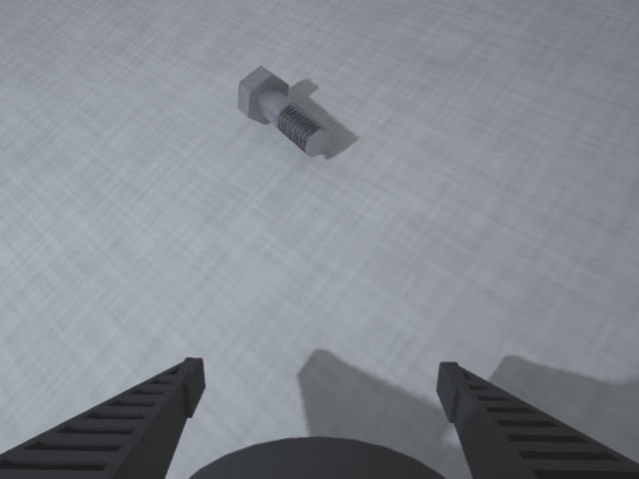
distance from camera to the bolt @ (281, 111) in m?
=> 0.231
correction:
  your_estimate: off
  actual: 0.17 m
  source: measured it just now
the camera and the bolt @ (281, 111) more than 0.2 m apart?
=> no
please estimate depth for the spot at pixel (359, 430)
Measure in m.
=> 0.129
